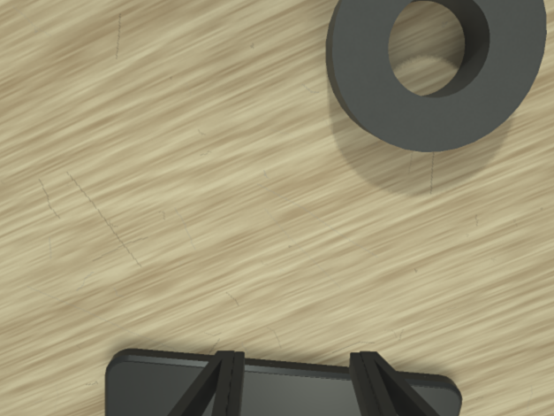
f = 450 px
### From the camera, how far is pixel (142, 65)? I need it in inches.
About 6.3 inches

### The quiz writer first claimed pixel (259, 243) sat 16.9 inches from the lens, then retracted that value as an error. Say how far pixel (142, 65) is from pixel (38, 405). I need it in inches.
About 6.1 inches

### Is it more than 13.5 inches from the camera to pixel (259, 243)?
No

